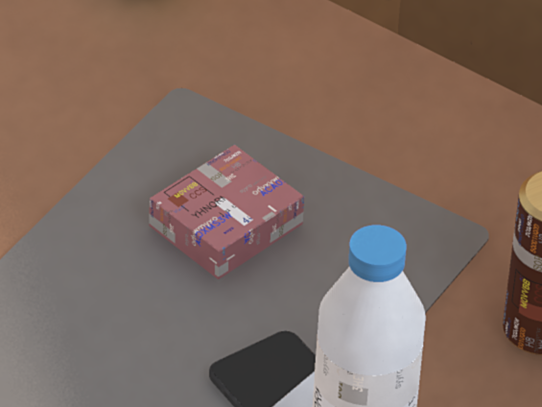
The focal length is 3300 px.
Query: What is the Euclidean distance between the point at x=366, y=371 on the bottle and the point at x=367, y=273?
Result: 0.06 m
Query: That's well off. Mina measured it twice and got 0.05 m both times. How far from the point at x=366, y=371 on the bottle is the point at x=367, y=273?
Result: 0.05 m
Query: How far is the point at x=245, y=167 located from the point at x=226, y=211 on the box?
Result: 0.04 m
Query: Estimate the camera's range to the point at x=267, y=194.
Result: 1.86 m
